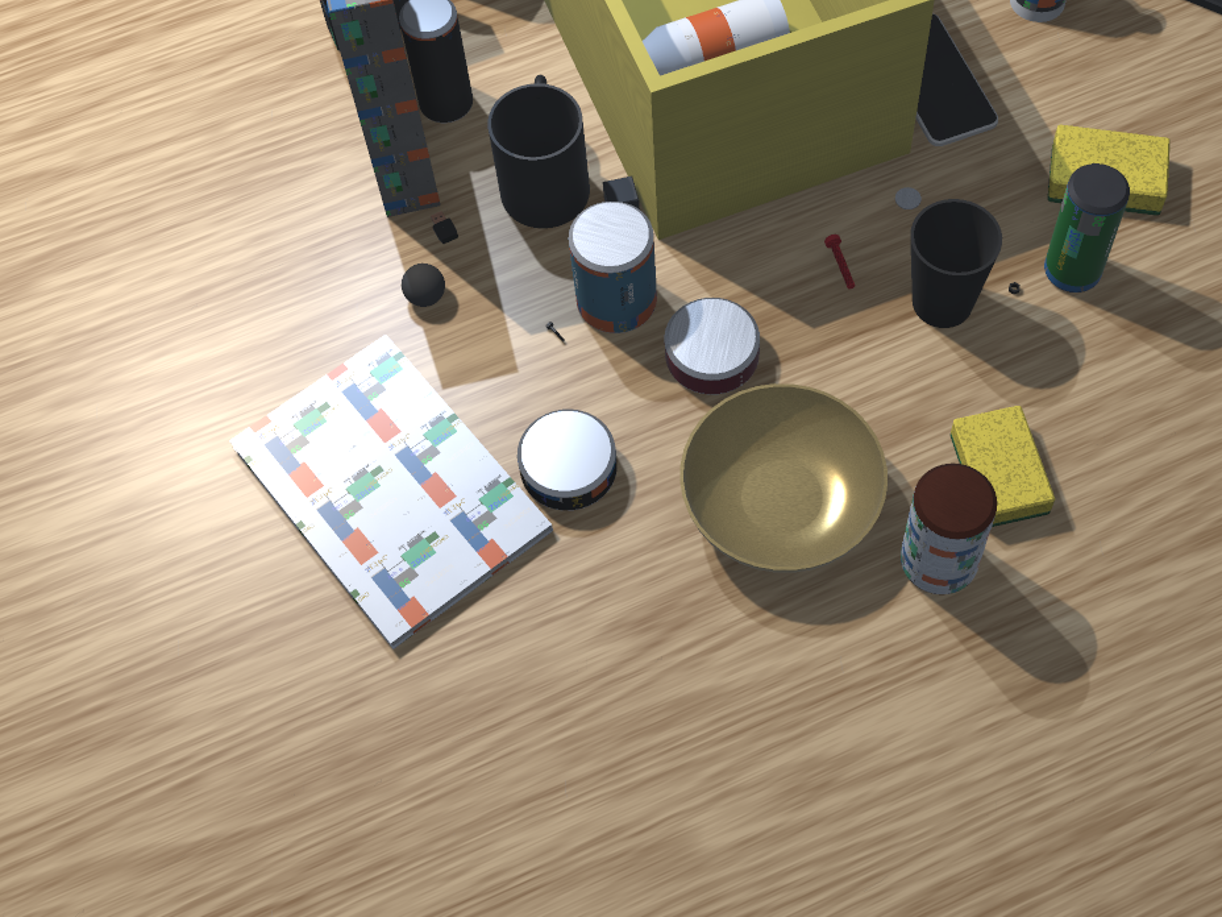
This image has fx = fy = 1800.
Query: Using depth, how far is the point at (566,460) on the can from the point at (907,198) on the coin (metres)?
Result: 0.43 metres
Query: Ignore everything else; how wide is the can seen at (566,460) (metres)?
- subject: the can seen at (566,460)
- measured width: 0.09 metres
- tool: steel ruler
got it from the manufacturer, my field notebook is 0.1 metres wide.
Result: 0.09 metres
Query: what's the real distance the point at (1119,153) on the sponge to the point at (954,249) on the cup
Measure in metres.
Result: 0.21 metres
